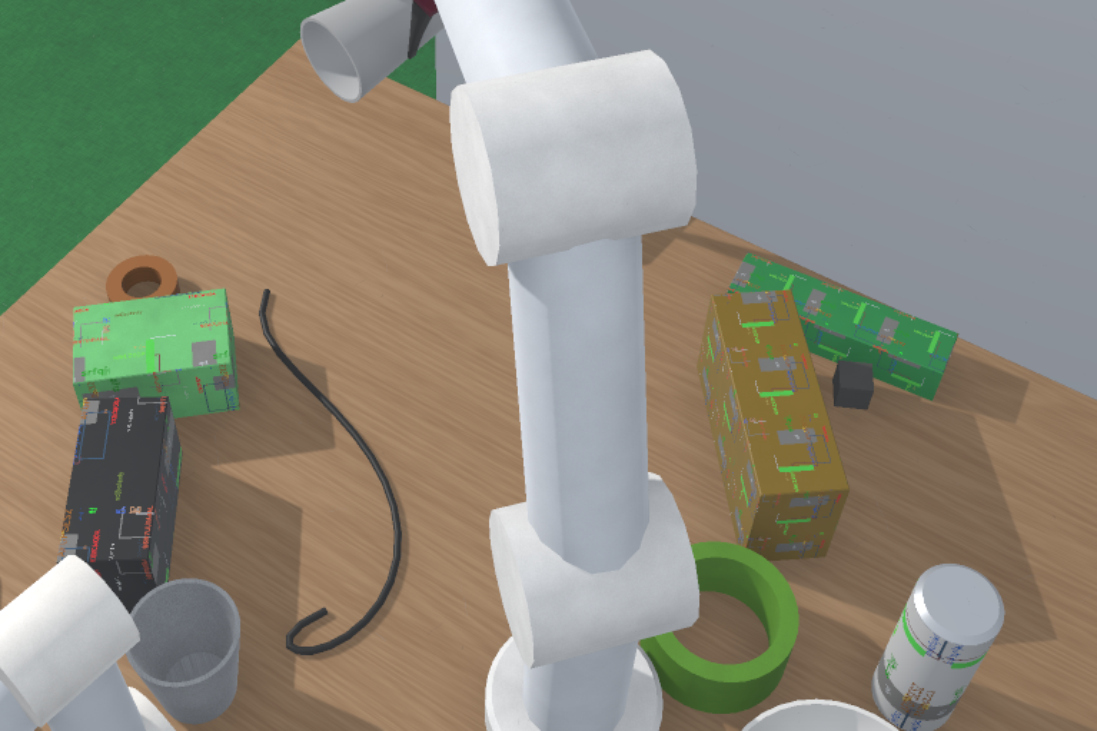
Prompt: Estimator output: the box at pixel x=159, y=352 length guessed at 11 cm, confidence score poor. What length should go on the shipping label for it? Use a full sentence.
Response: The overall length of the box at pixel x=159, y=352 works out to 11.6 cm.

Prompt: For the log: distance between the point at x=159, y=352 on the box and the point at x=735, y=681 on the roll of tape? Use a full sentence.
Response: A string stretched from the point at x=159, y=352 on the box to the point at x=735, y=681 on the roll of tape would measure 46.8 cm.

